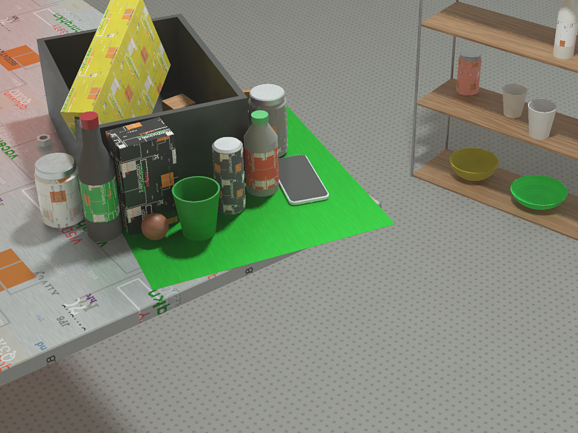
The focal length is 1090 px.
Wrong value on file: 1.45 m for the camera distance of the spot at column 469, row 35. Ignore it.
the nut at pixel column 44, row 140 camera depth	2.14 m
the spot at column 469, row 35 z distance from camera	3.39 m
